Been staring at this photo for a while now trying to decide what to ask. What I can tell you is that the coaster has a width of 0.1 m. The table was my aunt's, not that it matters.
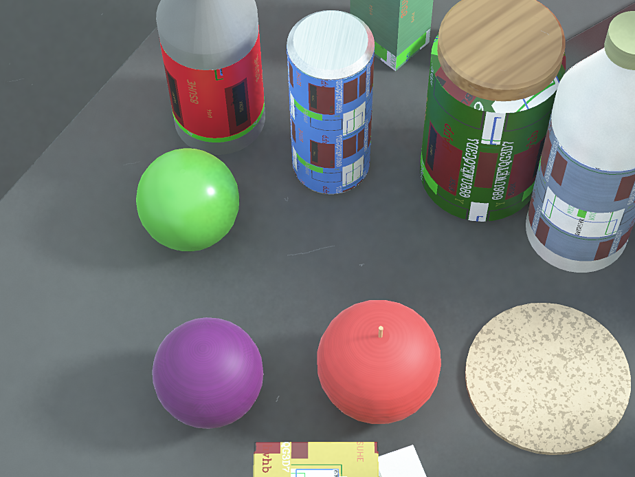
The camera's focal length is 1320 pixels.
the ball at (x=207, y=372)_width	0.064 m.
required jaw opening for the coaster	0.1 m.
